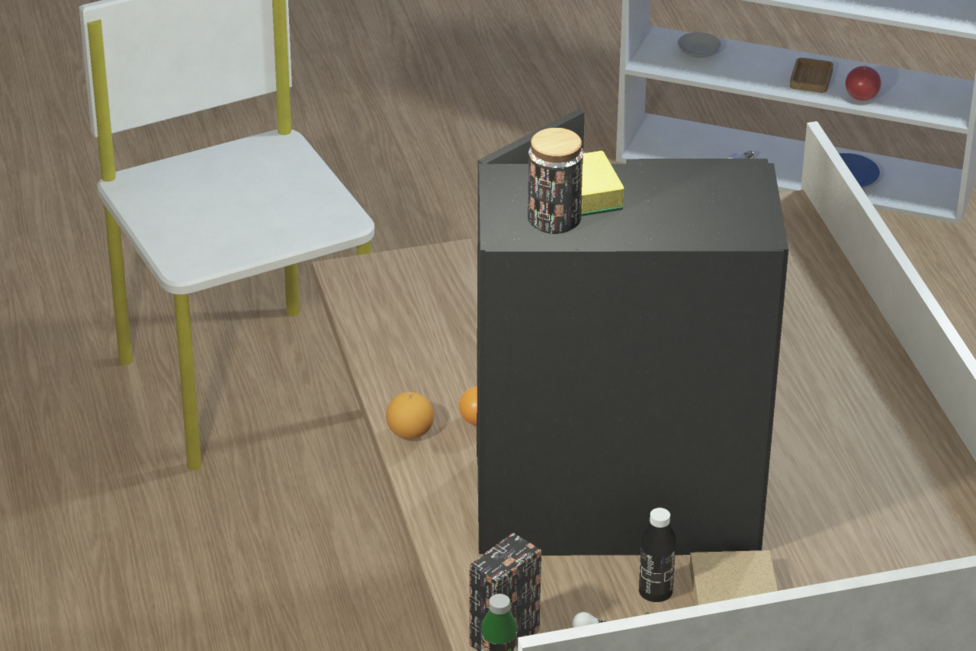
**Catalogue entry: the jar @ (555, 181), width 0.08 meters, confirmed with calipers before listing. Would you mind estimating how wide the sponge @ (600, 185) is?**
0.06 meters

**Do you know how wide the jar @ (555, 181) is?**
0.08 meters

